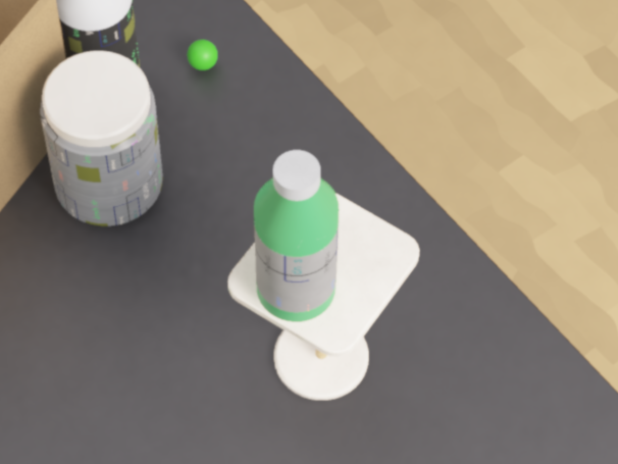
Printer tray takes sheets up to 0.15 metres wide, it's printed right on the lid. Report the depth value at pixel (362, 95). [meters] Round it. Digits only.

2.5

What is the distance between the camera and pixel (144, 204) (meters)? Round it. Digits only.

1.6

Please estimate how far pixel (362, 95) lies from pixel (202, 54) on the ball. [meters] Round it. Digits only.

0.9

